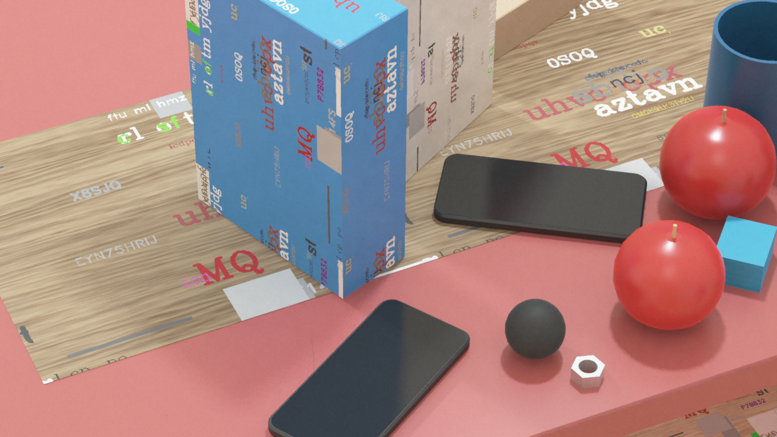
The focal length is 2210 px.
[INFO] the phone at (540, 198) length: 0.15 meters
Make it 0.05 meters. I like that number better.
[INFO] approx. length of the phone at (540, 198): 0.15 meters
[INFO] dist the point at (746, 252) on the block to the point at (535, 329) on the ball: 0.17 meters
